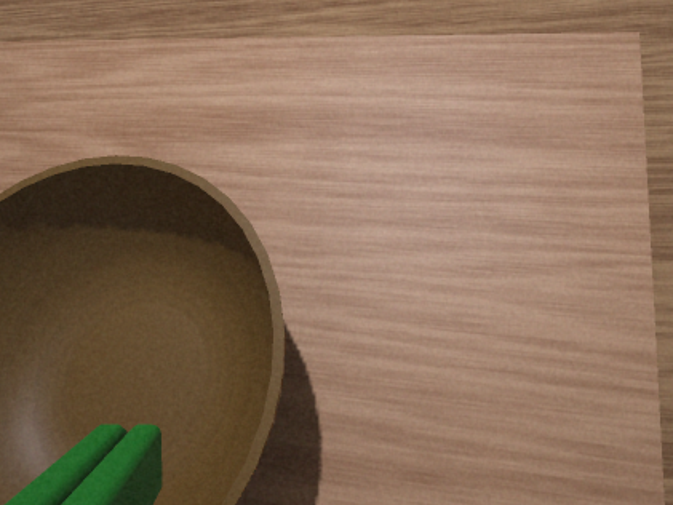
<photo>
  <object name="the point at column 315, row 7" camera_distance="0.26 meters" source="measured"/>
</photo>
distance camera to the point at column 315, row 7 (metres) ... 0.26
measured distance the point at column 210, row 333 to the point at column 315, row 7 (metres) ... 0.16
